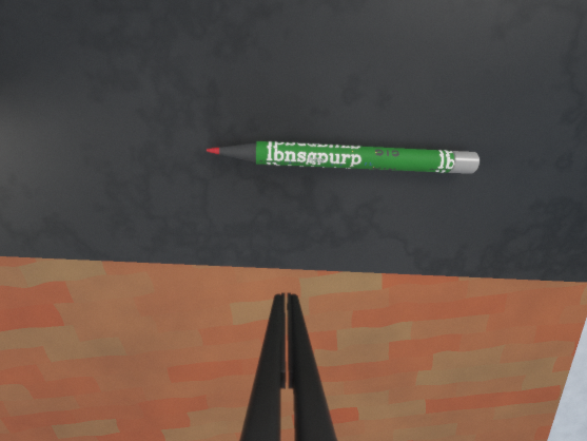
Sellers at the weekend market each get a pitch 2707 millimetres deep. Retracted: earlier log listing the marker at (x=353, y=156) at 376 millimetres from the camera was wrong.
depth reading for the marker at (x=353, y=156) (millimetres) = 183
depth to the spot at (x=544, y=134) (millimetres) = 197
